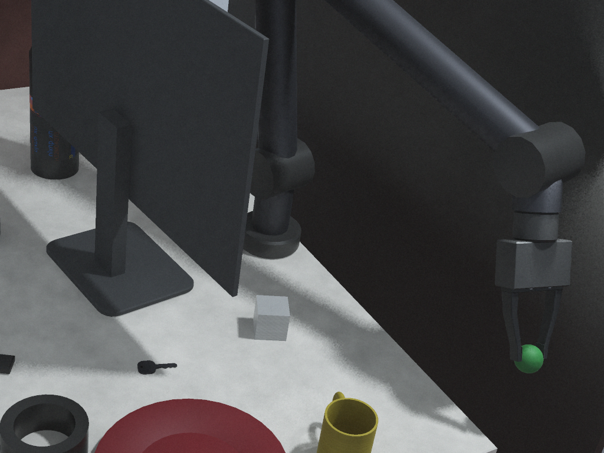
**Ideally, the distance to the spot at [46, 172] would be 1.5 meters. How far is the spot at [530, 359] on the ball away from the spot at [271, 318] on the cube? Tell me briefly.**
Around 0.39 meters.

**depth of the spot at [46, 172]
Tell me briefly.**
I'd estimate 1.82 meters.

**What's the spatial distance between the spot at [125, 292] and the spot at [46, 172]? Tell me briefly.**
My estimate is 0.38 meters.

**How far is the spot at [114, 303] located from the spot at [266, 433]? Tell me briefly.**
Estimated: 0.35 meters.

